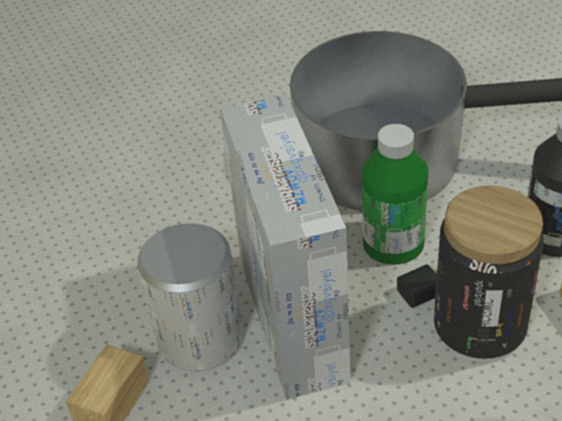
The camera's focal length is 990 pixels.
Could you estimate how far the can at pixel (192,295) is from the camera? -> 76.8 centimeters
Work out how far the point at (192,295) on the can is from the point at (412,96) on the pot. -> 39.7 centimeters
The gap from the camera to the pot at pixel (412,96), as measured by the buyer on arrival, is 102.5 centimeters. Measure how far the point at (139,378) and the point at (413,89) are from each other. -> 42.2 centimeters
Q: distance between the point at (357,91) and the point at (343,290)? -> 36.5 centimeters
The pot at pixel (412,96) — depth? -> 102.5 centimeters
